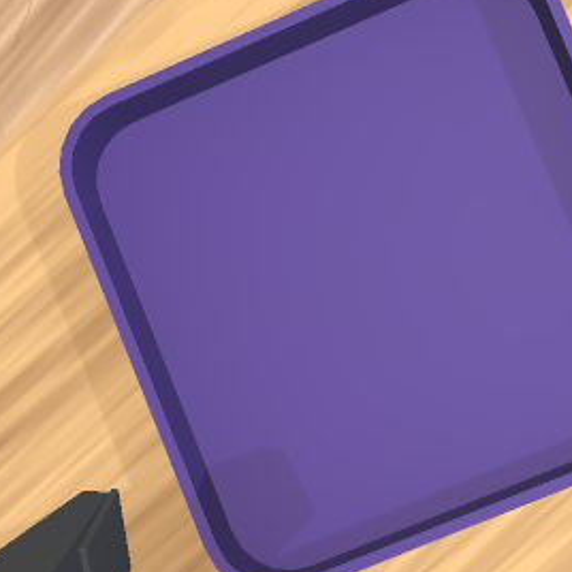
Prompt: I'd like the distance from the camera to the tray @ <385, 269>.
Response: 21.7 cm

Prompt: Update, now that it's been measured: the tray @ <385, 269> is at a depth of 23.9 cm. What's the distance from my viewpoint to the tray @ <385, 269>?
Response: 23.9 cm

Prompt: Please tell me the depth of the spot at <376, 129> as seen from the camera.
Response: 24.3 cm

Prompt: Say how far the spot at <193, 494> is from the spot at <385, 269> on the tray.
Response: 8.3 cm

